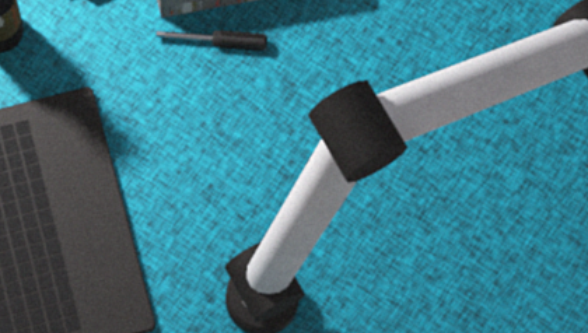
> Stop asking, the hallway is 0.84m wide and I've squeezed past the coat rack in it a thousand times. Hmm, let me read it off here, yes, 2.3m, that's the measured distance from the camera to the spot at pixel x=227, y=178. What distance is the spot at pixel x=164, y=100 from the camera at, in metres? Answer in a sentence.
The spot at pixel x=164, y=100 has a depth from the camera of 2.32m.
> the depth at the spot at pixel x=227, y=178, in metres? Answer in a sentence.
The distance between the lens and the spot at pixel x=227, y=178 is 2.3m.
